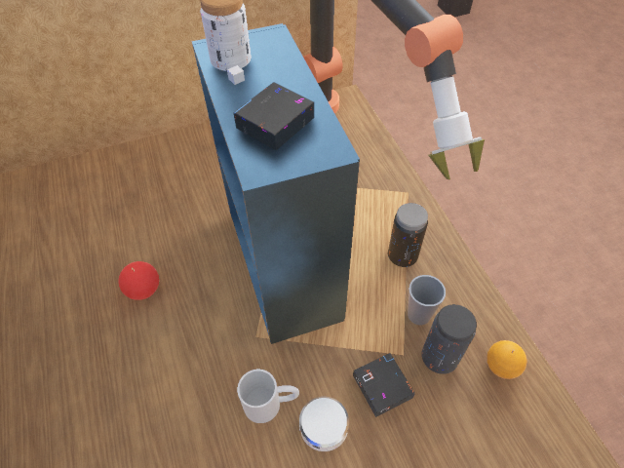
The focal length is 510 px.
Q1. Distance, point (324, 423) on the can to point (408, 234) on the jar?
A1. ~38.2 centimeters

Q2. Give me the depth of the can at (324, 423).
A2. ~85.6 centimeters

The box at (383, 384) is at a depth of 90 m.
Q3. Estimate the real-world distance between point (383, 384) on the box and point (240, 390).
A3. ~25.4 centimeters

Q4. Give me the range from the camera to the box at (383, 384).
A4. That 90 m doesn't fit this picture. I'd estimate 90.3 centimeters.

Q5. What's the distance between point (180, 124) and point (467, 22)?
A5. ~207.1 centimeters

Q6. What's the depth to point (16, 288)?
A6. ~106.1 centimeters

